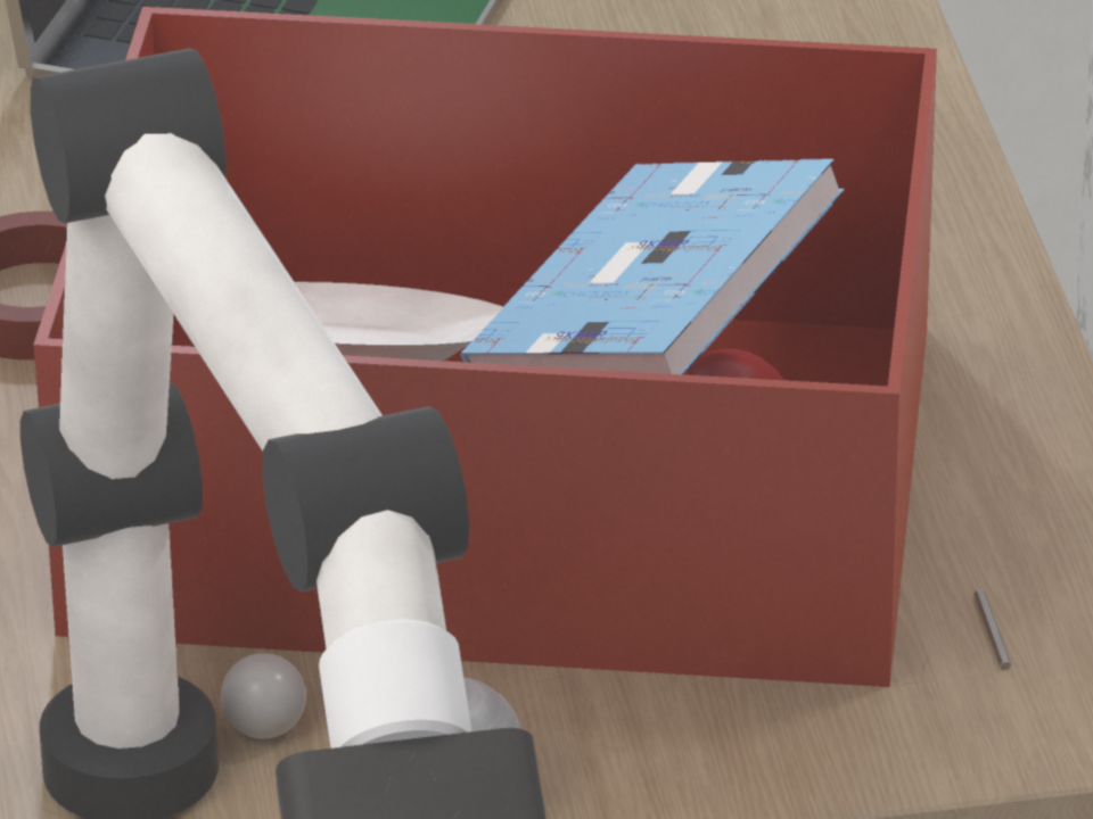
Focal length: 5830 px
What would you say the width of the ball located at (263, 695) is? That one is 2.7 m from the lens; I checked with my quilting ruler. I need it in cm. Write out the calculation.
Distance from the camera = 270.0 cm, as given
Opposite edges: (221, 695), (305, 695)
Size in the image = 305 − 221 = 84 px
Physical size = distance from the camera × size in the image ÷ focal length = 270.0 × 84 ÷ 5830 = 3.9 cm
